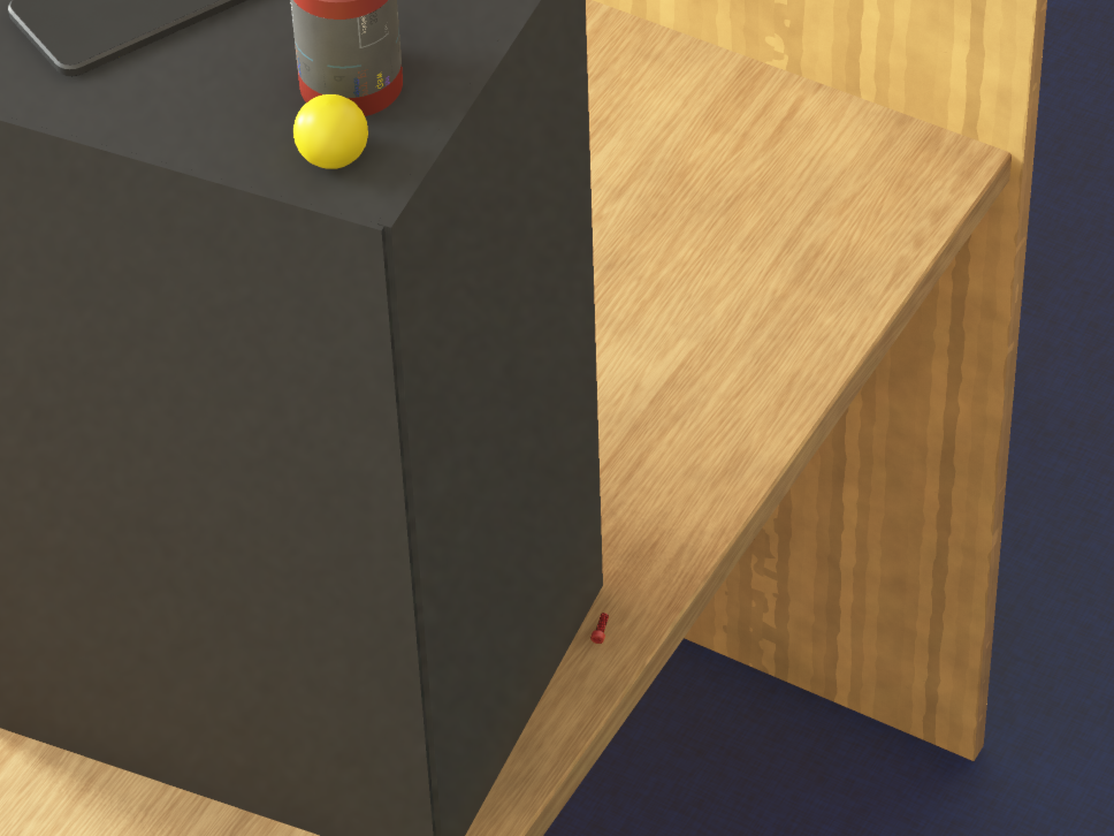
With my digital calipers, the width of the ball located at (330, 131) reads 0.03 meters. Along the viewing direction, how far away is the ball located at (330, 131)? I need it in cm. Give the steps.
Actual size ≈ 3.0 cm (given)
Opposite edges: (304, 105), (356, 157)
Size in the image = √((356 − 304)² + (157 − 105)²) = 74 px
Focal length ≈ 3800 px
Depth = focal length × actual size ÷ size in the image = 3800 × 3.0 ÷ 74 = 154.1 cm
